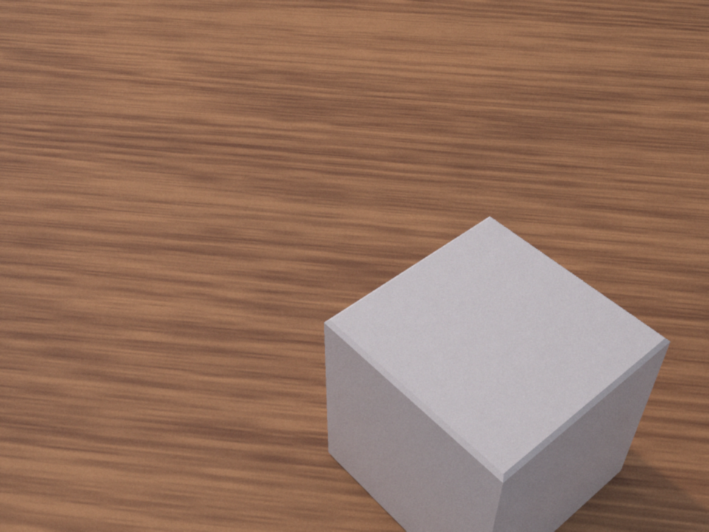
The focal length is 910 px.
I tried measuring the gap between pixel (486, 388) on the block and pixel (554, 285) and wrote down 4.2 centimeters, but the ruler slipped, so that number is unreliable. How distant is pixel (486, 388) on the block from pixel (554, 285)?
3.4 centimeters.
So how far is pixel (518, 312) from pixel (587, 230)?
10.4 centimeters.
